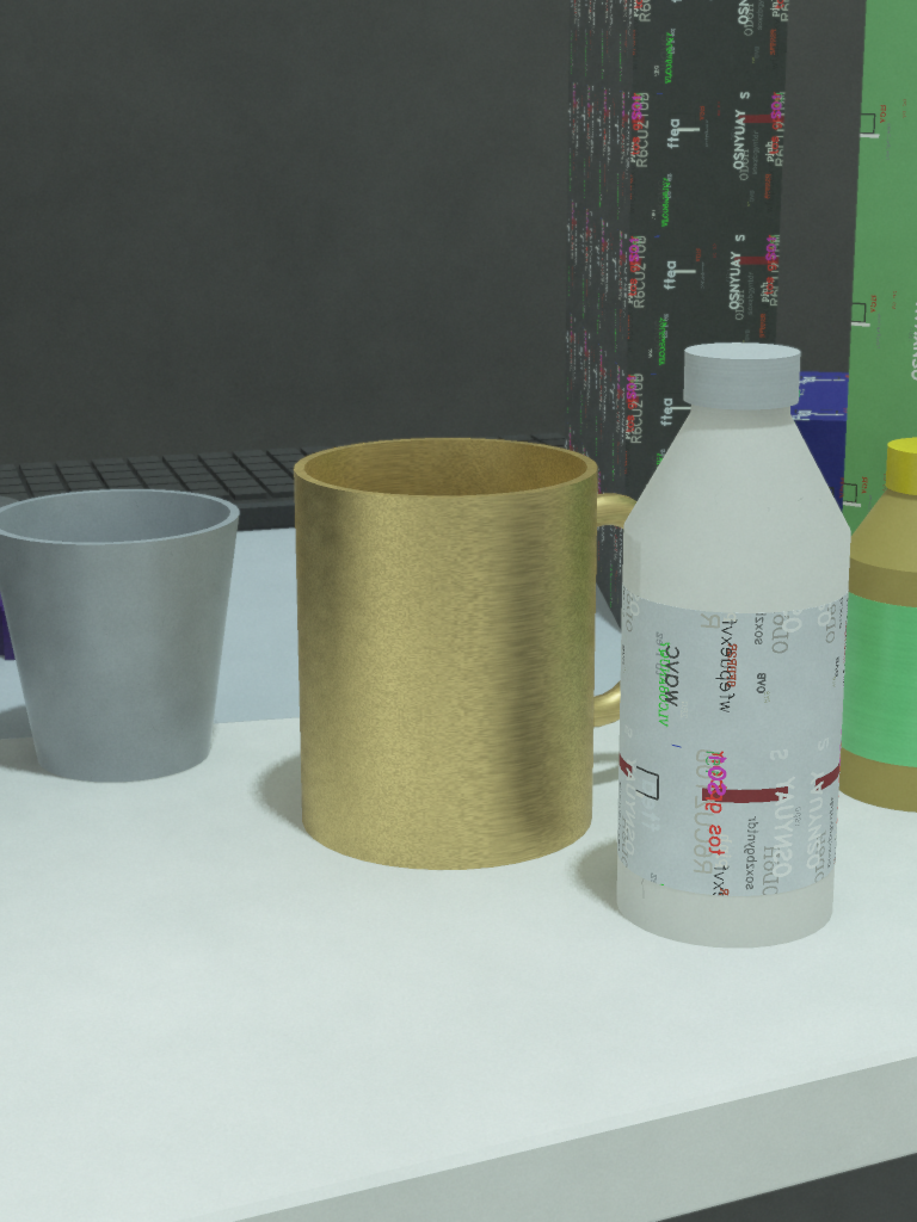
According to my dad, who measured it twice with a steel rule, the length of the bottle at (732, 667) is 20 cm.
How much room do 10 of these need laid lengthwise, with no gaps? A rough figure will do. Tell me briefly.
That comes to 200 cm.
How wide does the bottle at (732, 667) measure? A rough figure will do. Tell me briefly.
7 cm
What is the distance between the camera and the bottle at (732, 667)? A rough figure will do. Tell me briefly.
That's 68 cm.
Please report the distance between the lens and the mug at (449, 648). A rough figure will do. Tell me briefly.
The depth is 74 cm.
